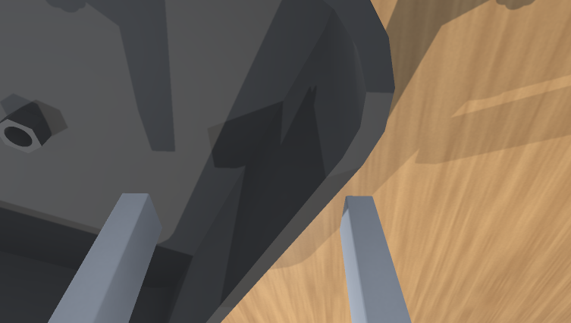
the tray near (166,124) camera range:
8.9 cm
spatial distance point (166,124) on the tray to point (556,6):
9.3 cm
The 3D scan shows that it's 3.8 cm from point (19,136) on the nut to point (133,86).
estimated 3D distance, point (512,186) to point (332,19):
8.1 cm
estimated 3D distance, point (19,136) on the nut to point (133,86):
3.8 cm
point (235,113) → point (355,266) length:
4.7 cm
